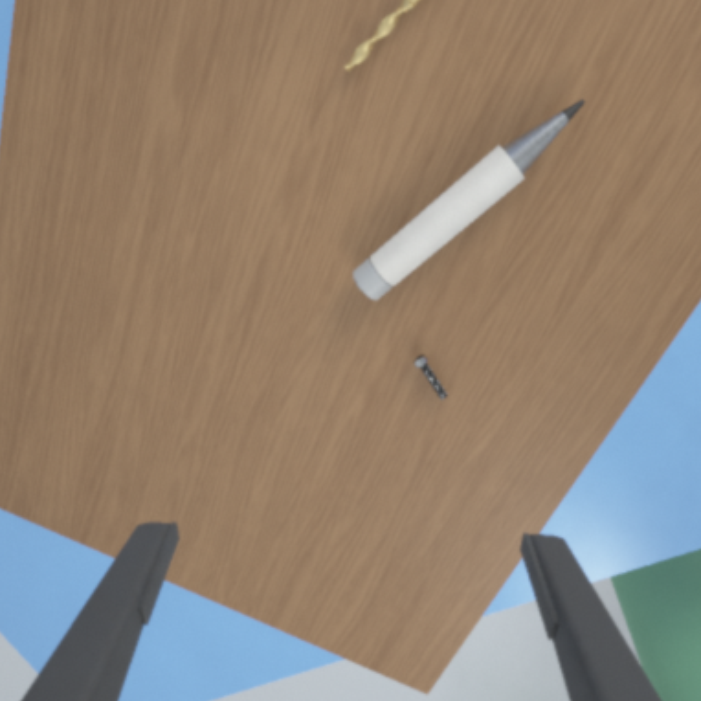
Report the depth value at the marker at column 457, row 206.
roughly 27.3 cm

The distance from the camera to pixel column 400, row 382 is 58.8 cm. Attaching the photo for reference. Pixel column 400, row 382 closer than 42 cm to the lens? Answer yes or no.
no

